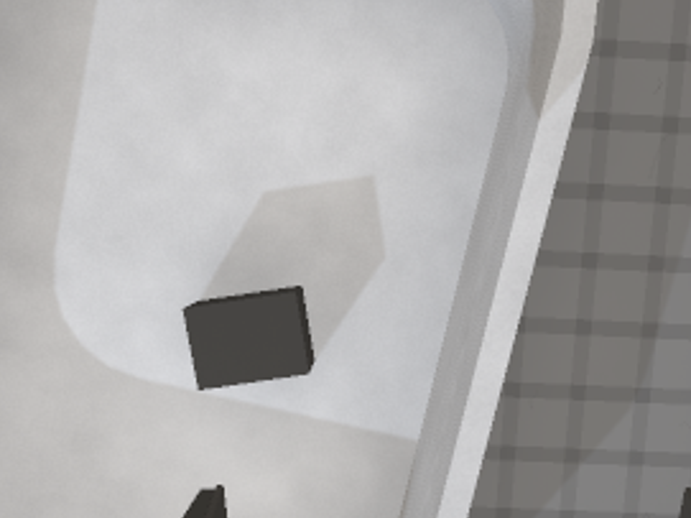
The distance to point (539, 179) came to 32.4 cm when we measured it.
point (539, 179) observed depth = 32.4 cm
